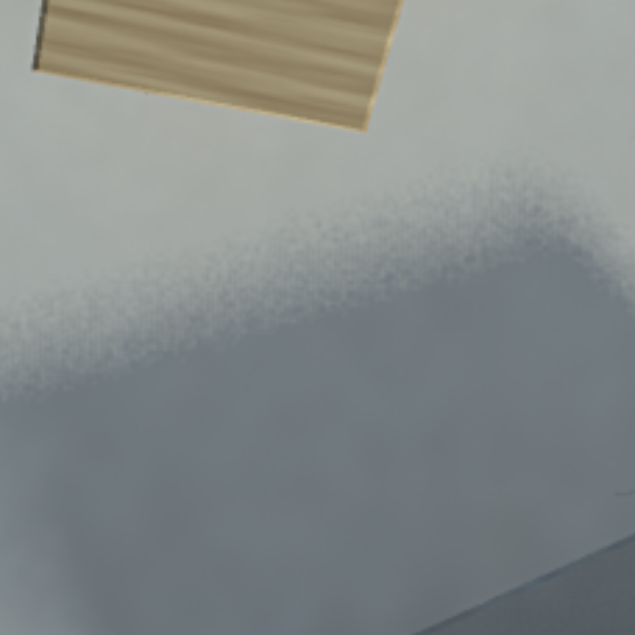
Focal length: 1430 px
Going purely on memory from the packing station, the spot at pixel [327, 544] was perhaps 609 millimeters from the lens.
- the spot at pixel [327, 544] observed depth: 242 millimeters
